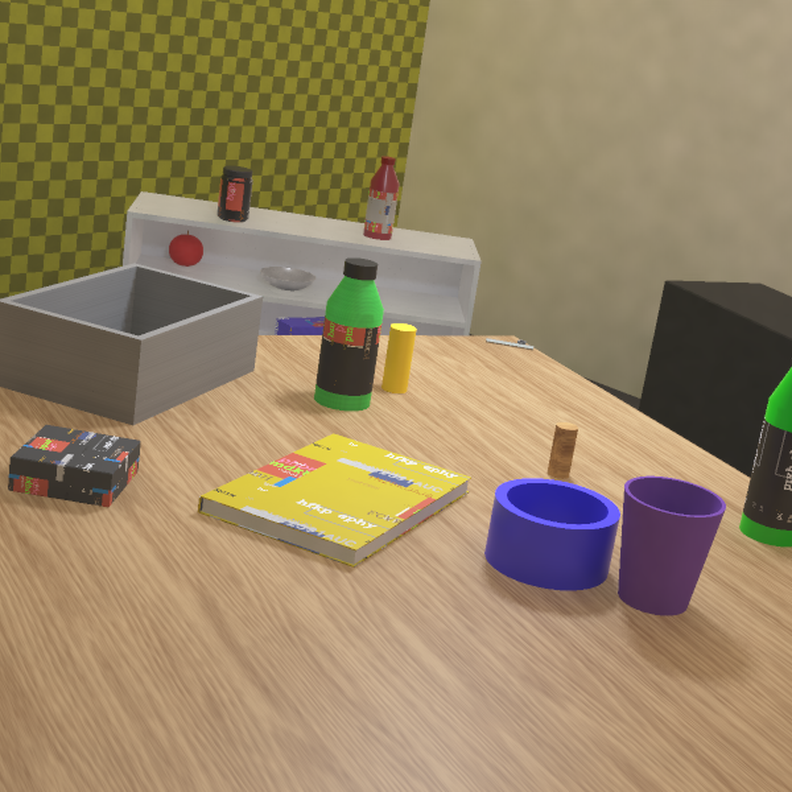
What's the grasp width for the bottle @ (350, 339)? About 5 cm
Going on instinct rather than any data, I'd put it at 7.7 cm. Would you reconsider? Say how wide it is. About 5 cm
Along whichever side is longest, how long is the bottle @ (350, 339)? About 14 cm
